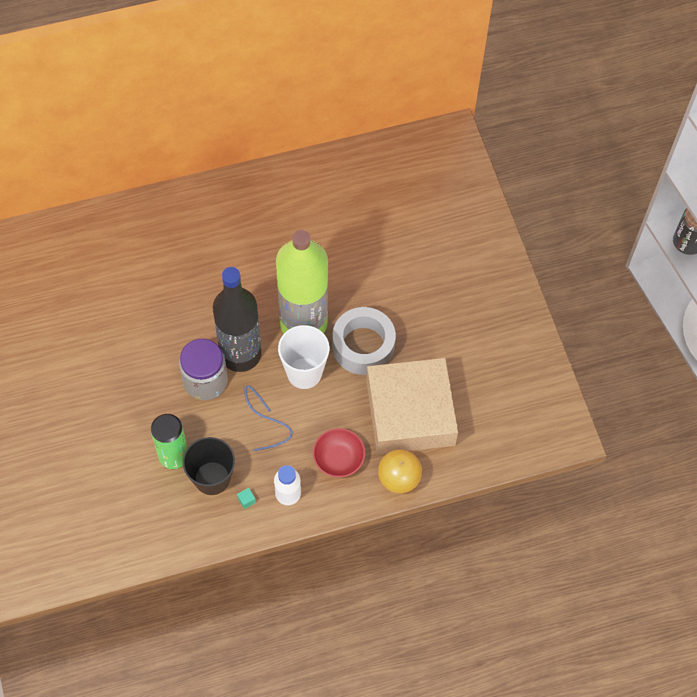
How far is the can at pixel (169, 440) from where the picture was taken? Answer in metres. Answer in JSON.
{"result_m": 2.43}
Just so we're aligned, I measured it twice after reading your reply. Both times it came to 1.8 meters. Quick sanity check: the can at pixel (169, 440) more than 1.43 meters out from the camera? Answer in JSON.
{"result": true}
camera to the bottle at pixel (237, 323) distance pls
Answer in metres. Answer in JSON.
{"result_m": 1.82}
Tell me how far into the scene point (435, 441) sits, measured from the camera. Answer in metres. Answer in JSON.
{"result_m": 1.88}
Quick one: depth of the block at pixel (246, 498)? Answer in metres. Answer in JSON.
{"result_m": 1.85}
